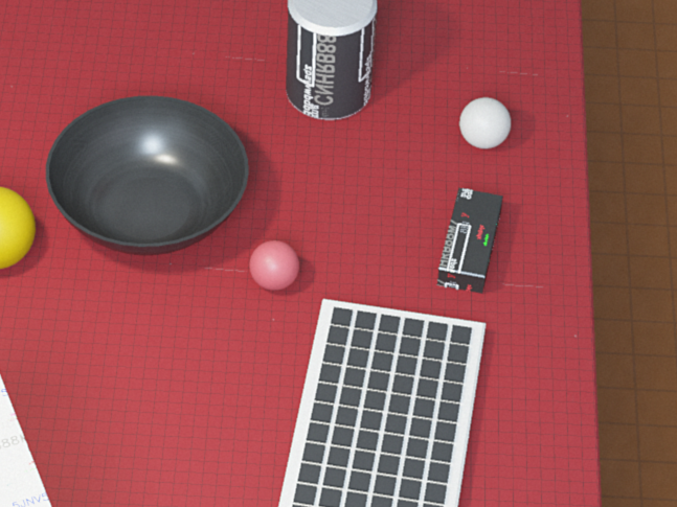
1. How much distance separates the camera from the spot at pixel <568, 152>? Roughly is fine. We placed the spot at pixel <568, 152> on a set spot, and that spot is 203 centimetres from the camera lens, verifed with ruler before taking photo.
203 centimetres.
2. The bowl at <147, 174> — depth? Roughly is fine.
199 centimetres.
